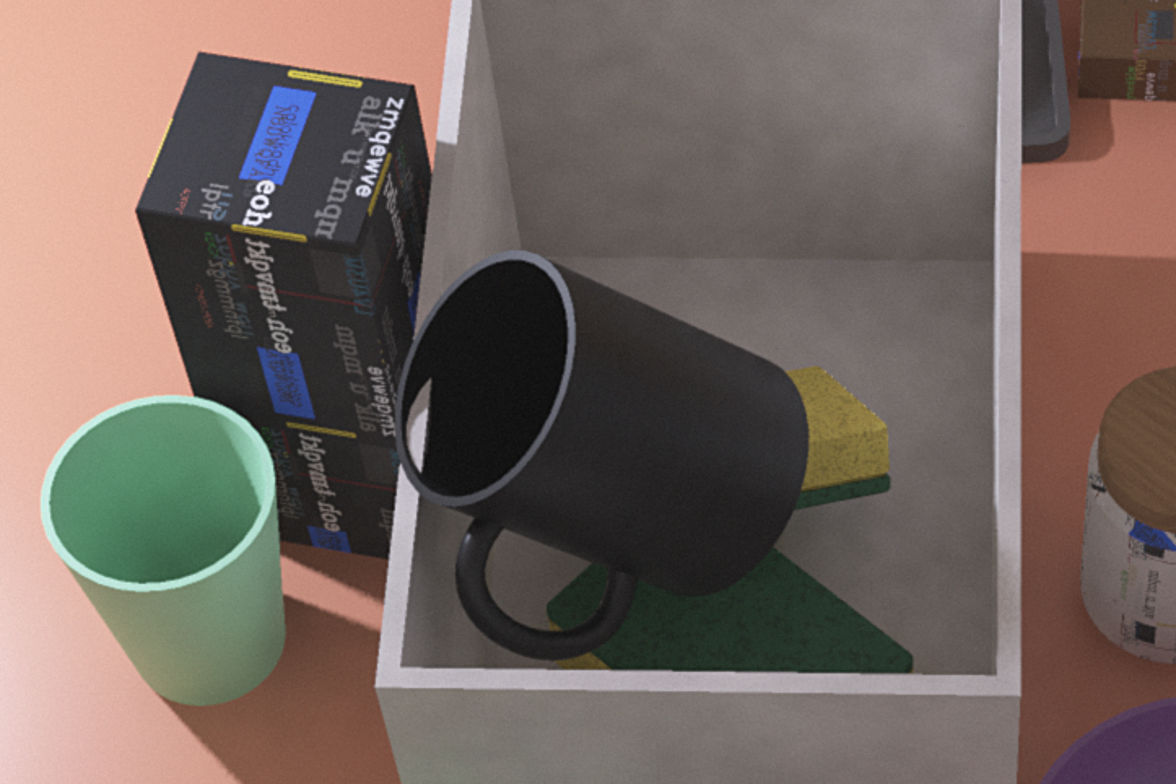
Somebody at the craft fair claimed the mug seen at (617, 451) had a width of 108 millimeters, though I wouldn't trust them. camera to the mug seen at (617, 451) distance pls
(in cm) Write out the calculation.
Physical size ≈ 13.0 cm
Opposite edges: (397, 395), (760, 560)
Apparent size = sqrt((760 - 397)^2 + (560 - 395)^2) = 399 px
Focal length ≈ 3470 px
Depth = focal length * physical size / apparent size = 3470 * 13.0 / 399 = 113.1 cm
